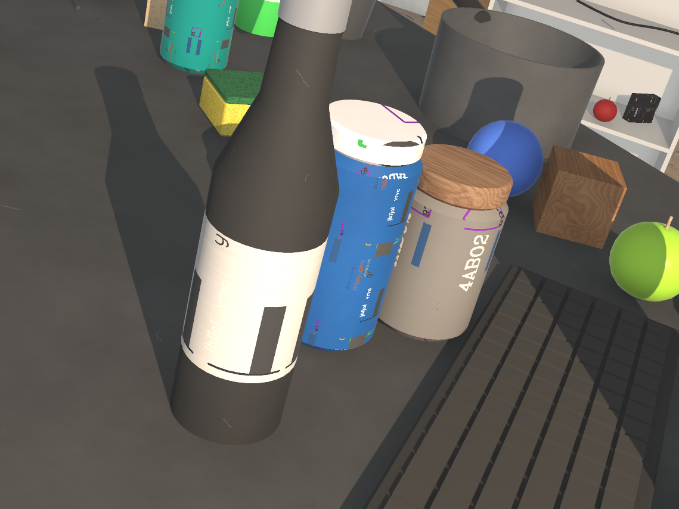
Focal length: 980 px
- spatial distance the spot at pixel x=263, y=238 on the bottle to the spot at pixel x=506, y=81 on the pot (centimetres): 54
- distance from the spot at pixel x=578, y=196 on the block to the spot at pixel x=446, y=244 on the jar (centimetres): 25
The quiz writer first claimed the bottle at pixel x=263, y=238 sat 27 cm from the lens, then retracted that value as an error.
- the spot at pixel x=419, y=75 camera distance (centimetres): 111
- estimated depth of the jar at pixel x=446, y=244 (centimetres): 59
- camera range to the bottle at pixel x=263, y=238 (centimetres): 44
